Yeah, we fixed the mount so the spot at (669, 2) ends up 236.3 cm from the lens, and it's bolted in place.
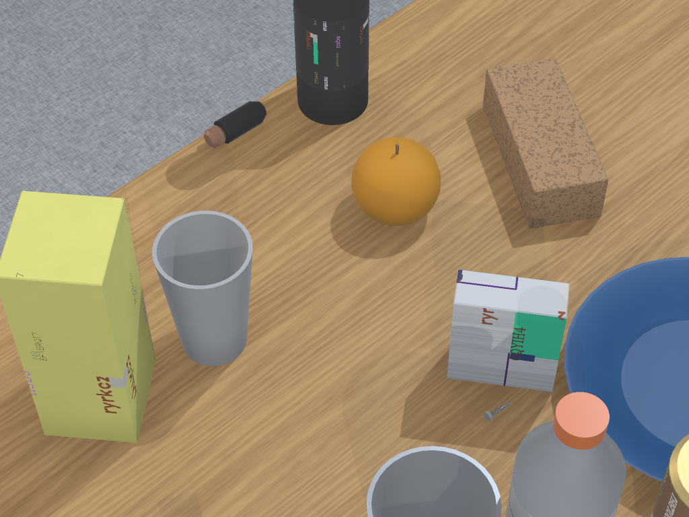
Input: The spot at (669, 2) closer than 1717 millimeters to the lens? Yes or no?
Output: no
